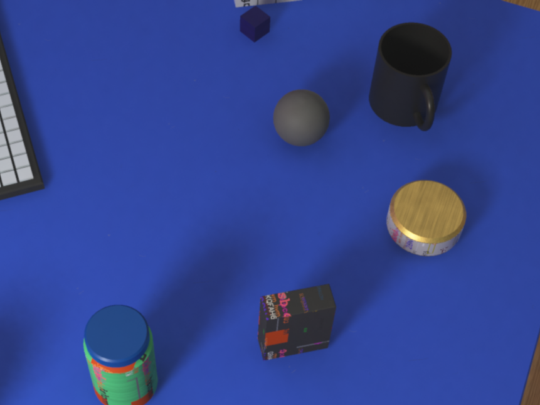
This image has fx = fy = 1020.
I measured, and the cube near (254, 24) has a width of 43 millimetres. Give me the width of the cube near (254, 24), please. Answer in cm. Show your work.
Real size ≈ 4.3 cm (from the question)
Answer: 4.3 cm
